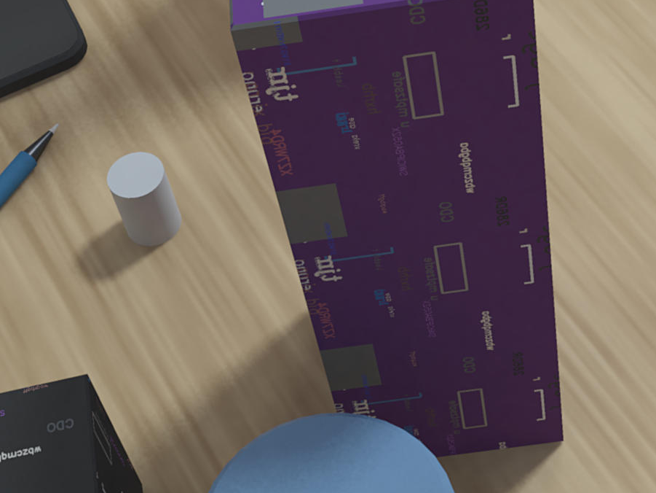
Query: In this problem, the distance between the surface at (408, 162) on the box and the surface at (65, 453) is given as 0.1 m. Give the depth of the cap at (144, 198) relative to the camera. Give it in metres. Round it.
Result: 0.43 m
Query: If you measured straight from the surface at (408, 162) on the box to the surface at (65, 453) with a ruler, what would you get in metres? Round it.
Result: 0.1 m
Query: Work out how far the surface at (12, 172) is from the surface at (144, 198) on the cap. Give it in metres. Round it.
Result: 0.05 m
